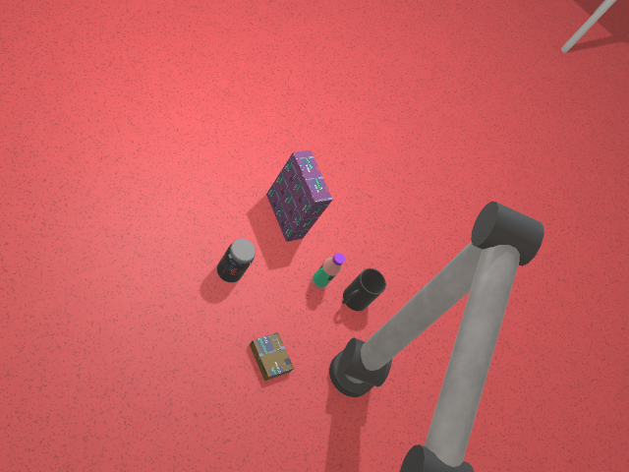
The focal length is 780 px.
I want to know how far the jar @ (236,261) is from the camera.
1.9 meters
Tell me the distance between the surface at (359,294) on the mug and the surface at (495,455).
0.55 meters
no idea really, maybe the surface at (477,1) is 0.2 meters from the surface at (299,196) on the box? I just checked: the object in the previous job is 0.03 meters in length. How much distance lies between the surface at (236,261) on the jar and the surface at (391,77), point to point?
1.03 meters
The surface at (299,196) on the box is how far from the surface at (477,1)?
1.45 meters
